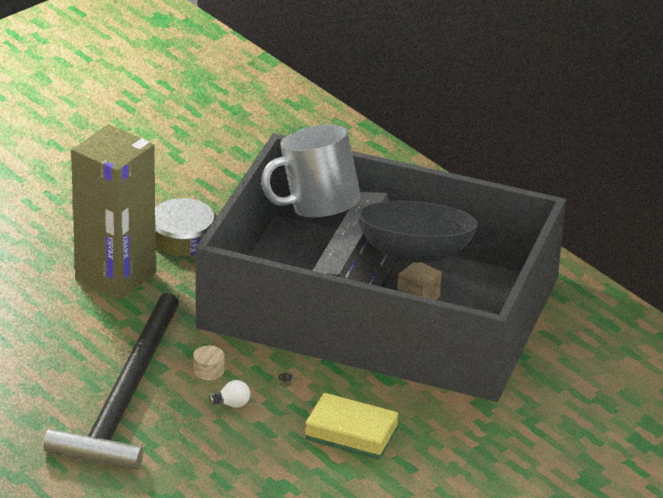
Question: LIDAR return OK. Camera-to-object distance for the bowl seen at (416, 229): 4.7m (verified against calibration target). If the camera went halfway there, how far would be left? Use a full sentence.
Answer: That would be 2.35m.

